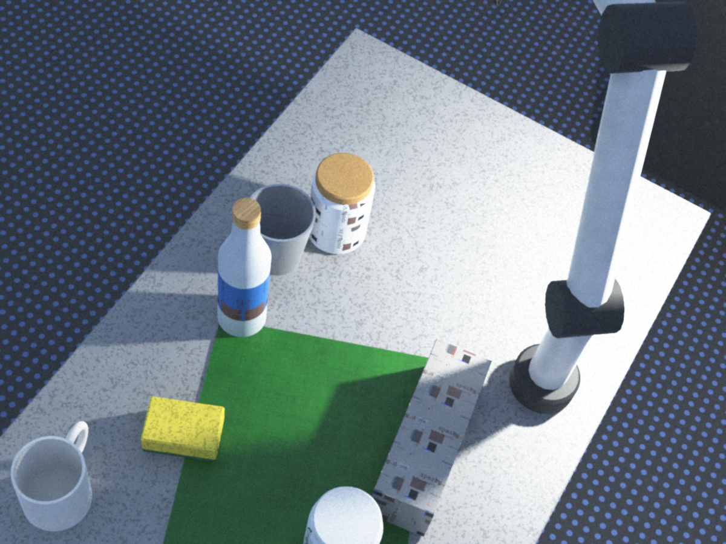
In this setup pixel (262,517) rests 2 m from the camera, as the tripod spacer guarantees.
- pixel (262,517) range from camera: 2 m.
